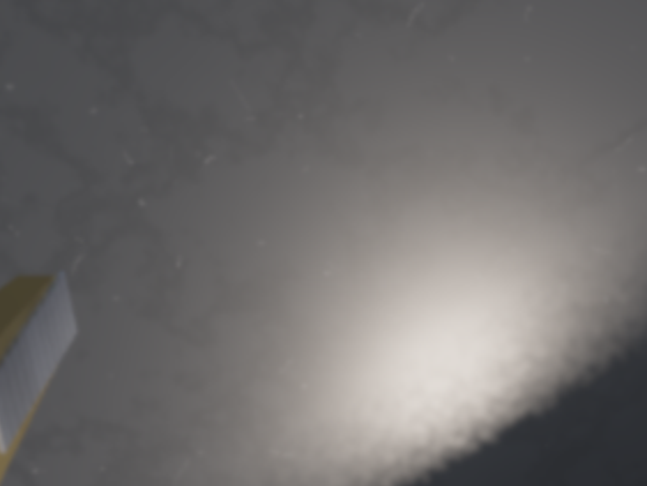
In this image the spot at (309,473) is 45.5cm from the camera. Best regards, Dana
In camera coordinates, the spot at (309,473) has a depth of 45.5cm.
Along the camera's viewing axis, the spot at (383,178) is 38cm out.
